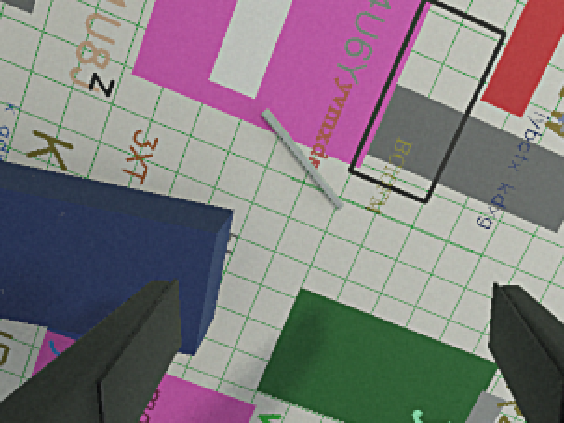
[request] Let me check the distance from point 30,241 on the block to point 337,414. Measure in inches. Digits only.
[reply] 5.5
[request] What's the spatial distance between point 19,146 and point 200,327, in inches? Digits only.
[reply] 3.9
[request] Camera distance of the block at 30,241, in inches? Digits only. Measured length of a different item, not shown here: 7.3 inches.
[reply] 7.5
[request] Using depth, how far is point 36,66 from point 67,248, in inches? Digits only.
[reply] 2.7
